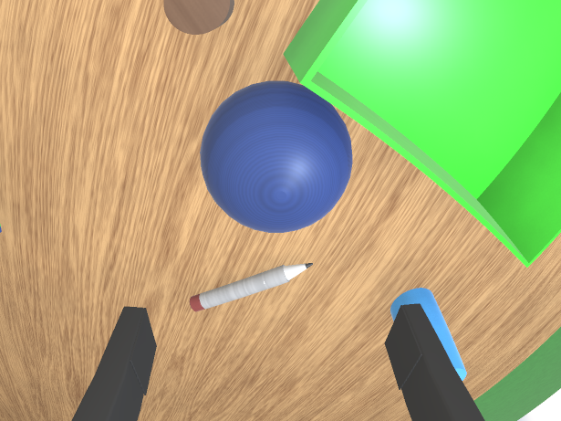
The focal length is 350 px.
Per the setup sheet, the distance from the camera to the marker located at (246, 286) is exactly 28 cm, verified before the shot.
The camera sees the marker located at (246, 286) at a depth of 28 cm.
